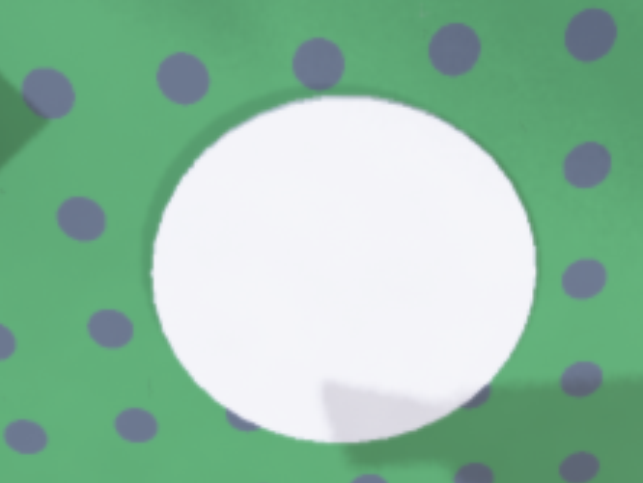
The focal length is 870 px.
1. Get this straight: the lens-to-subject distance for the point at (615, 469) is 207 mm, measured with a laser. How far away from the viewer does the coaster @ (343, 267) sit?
181 mm
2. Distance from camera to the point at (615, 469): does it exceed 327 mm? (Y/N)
N
